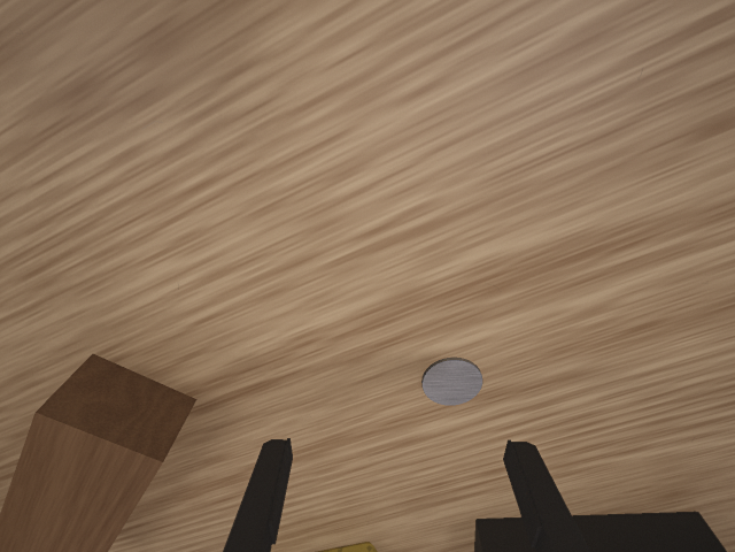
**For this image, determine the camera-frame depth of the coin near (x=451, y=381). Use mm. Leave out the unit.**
156

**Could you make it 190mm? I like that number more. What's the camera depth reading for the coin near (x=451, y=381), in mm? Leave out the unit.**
156

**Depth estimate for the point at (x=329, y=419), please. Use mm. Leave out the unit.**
170

